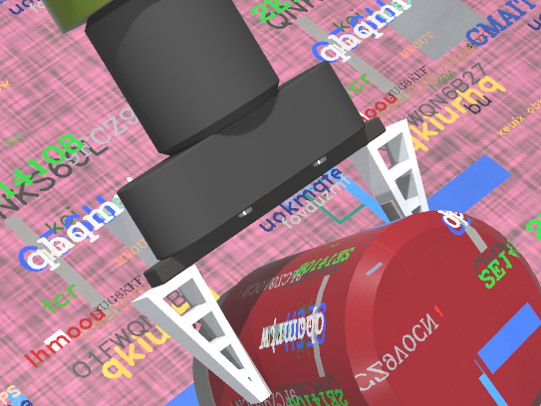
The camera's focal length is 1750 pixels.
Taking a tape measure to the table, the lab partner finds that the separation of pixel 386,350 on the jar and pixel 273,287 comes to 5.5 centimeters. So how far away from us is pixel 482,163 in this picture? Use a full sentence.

The distance between the lens and pixel 482,163 is 84.7 centimeters.

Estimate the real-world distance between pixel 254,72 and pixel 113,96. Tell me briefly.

Straight-line distance, pixel 254,72 to pixel 113,96: 41.8 centimeters.

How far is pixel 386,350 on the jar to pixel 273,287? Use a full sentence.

A straight line from pixel 386,350 on the jar to pixel 273,287 would be 5.5 centimeters long.

